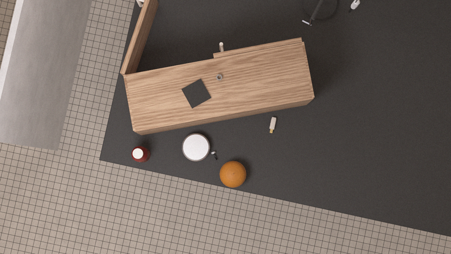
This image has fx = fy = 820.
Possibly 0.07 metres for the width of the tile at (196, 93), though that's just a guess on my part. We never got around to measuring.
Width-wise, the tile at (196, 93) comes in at 0.06 metres.
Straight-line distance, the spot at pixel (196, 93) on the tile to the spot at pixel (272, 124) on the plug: 0.31 metres.
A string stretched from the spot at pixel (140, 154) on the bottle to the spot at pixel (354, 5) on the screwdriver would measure 0.75 metres.
